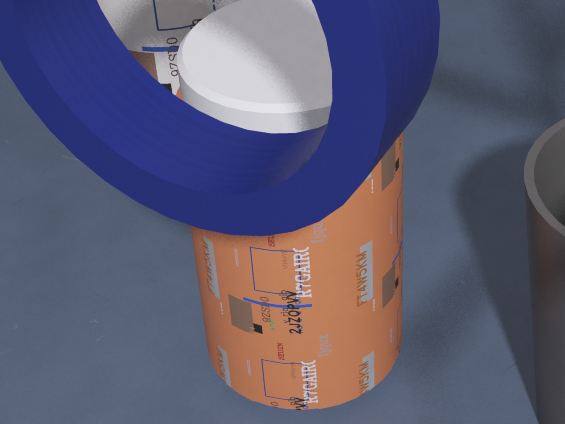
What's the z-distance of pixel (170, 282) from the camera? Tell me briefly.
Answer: Around 500 mm.
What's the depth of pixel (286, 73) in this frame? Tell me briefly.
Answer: Close to 366 mm.
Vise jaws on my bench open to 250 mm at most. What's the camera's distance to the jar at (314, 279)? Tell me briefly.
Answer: The depth is 393 mm.
